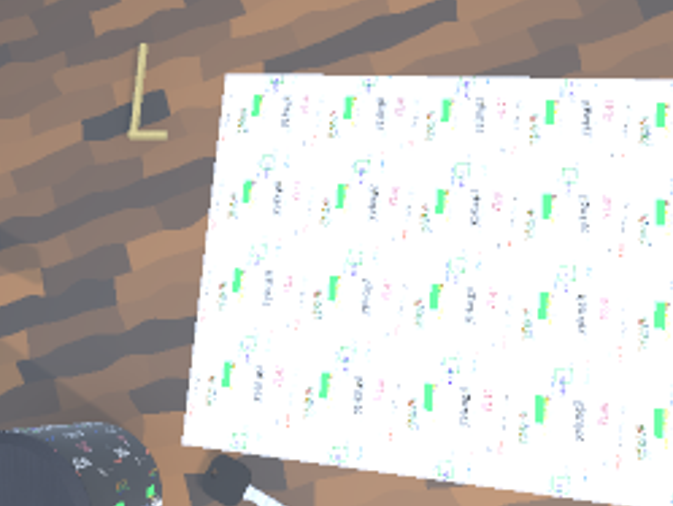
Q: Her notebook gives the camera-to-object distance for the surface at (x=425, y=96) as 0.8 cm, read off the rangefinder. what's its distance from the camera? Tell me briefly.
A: It looks closer to 34.9 cm, so I'd double-check that 0.8 cm.
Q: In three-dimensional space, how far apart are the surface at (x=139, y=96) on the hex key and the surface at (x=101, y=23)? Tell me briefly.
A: approx 5.9 cm
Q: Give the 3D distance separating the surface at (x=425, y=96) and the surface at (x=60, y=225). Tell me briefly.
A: Estimated: 21.5 cm.
